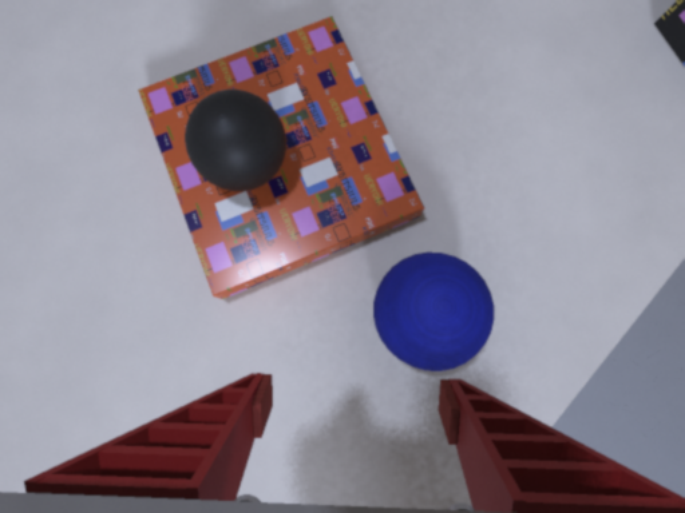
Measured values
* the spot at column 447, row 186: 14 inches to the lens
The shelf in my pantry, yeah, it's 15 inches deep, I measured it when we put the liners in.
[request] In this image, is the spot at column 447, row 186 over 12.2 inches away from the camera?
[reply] Yep
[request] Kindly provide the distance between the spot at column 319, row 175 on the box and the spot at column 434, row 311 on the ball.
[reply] 5.7 inches
